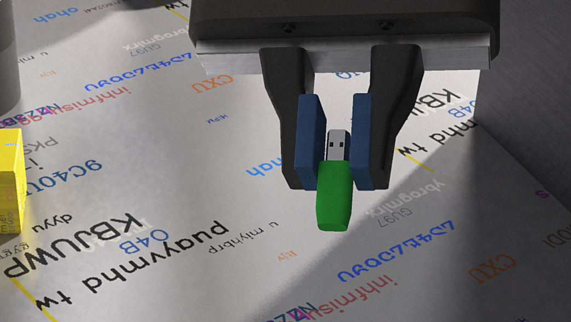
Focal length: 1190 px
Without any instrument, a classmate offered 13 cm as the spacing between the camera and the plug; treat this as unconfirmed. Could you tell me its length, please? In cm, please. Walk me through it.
Depth: about 41.0 cm
Opposite edges: (332, 231), (338, 130)
Size in the image = sqrt((338 - 332)^2 + (231 - 130)^2) = 101 px
Actual size = depth * size in the image / focal length = 41.0 * 101 / 1190 = 3.5 cm
